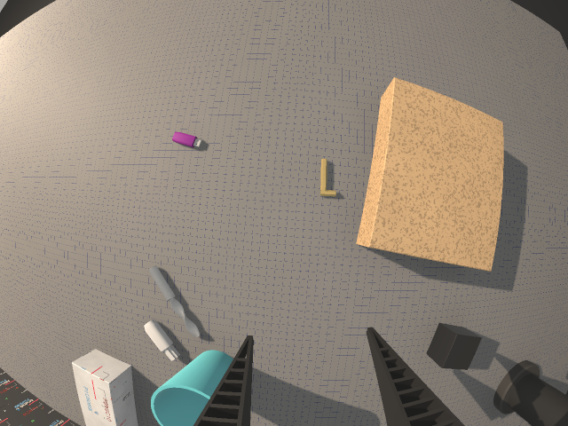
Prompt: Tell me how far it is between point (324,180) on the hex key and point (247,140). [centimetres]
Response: 9

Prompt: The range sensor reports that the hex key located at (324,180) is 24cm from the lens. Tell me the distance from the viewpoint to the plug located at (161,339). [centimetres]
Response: 23

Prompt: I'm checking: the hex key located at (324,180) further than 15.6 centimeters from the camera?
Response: yes

